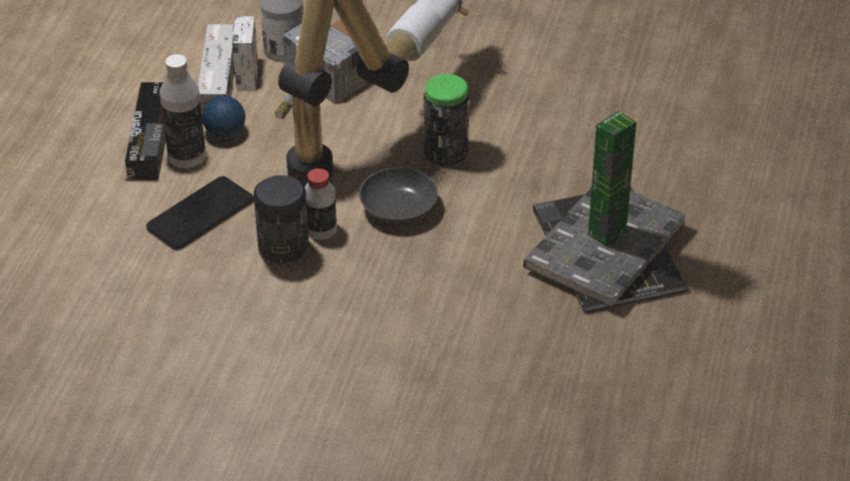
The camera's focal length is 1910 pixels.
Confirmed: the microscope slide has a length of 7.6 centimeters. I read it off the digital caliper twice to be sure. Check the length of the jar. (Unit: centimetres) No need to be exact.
roughly 14 centimeters
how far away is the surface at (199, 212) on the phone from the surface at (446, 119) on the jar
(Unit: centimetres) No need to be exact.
roughly 39 centimeters
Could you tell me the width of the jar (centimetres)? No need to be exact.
roughly 7 centimeters
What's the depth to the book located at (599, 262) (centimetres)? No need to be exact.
roughly 269 centimeters
